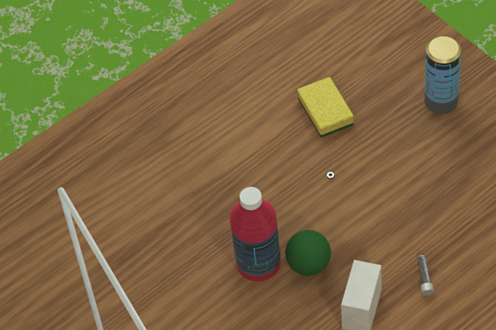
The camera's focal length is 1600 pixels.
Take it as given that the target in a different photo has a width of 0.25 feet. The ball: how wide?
0.2 feet
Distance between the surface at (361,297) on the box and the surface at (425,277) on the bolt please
0.4 feet
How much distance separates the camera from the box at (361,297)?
7.3 feet
